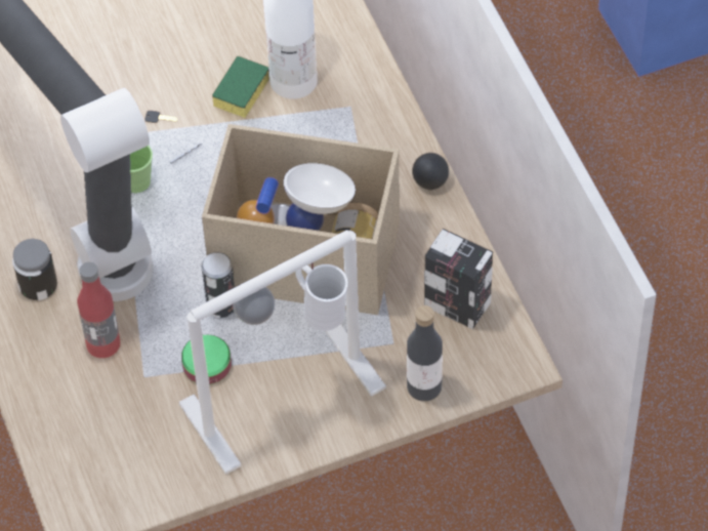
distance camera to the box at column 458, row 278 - 4.13 m
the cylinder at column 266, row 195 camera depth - 4.19 m
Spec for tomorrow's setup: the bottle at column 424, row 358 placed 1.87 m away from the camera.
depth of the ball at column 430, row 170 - 4.35 m
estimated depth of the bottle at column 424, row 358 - 4.04 m
